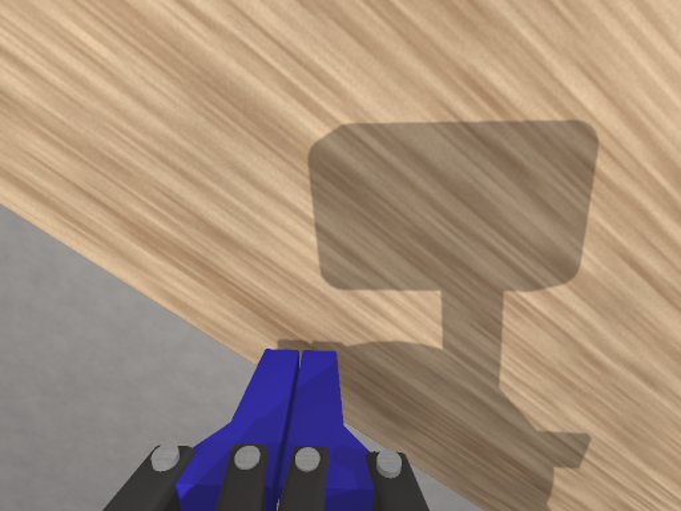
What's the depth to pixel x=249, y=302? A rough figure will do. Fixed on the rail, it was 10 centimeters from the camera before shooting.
The distance from the camera to pixel x=249, y=302 is 10 centimeters.

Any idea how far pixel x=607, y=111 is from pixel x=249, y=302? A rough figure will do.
Measured in 3D, the distance from pixel x=607, y=111 to pixel x=249, y=302 is 10 centimeters.

